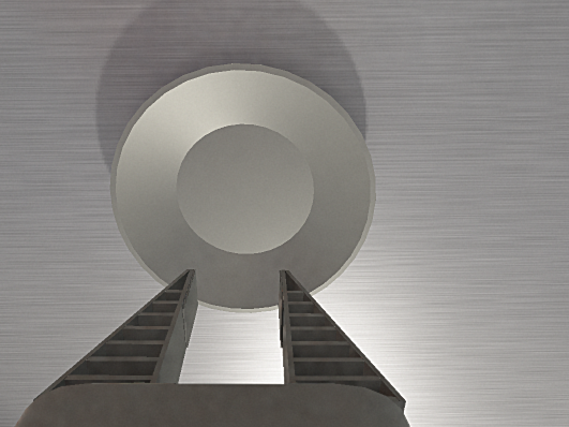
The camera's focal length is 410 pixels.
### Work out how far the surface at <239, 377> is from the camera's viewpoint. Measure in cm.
Along the camera's viewing axis, the surface at <239, 377> is 30.1 centimeters out.

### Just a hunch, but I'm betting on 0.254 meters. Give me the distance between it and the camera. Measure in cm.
Relative to the camera, the surface at <239, 377> sits at a depth of 30.1 centimeters.

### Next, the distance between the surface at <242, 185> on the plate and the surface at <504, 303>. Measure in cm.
Going straight from the surface at <242, 185> on the plate to the surface at <504, 303> covers 19.6 centimeters.

